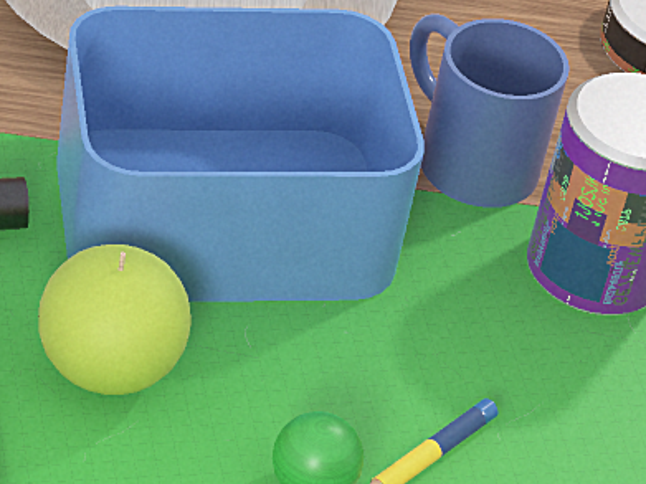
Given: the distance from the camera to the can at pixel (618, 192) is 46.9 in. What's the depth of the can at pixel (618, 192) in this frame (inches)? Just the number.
46.9
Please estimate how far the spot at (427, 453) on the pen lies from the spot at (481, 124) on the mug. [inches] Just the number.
7.9
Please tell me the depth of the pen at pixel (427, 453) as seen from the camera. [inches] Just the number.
45.4
